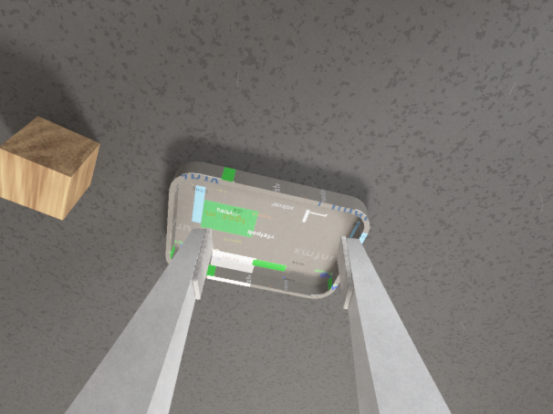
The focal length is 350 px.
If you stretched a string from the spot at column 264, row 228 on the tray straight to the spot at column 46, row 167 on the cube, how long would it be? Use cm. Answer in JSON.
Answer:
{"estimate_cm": 14.6}
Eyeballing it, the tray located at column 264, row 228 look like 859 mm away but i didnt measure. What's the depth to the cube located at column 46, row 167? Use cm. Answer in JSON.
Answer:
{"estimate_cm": 20}
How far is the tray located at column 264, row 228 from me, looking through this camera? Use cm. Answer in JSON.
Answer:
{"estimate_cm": 27.1}
